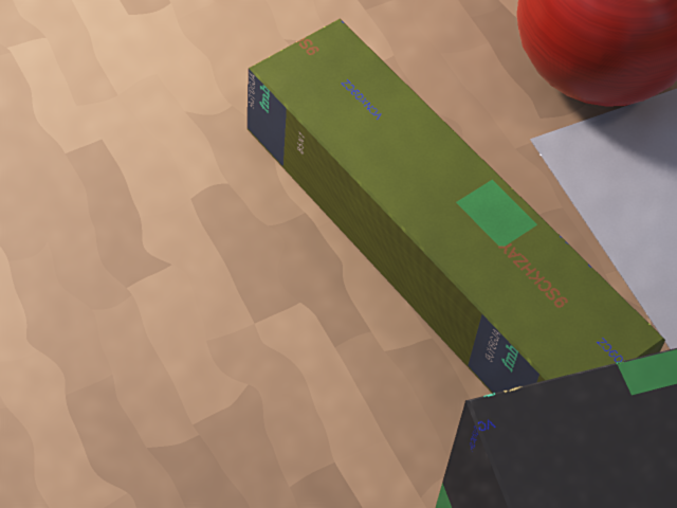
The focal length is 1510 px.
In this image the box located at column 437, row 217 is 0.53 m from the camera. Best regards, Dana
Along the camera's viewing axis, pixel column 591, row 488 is 0.34 m out.
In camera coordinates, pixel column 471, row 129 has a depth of 0.6 m.
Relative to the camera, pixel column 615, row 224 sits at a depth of 0.58 m.
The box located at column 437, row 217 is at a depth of 0.53 m.
